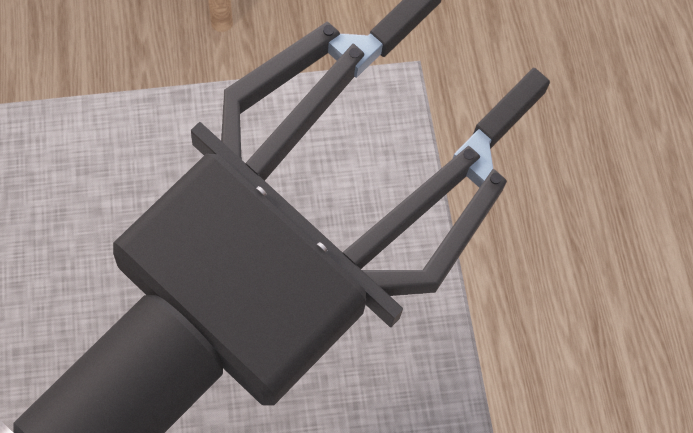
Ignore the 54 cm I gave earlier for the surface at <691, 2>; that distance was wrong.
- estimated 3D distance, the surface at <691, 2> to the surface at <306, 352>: 153.6 cm.
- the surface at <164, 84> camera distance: 196.9 cm.
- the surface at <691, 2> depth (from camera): 203.9 cm.
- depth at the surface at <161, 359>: 60.2 cm.
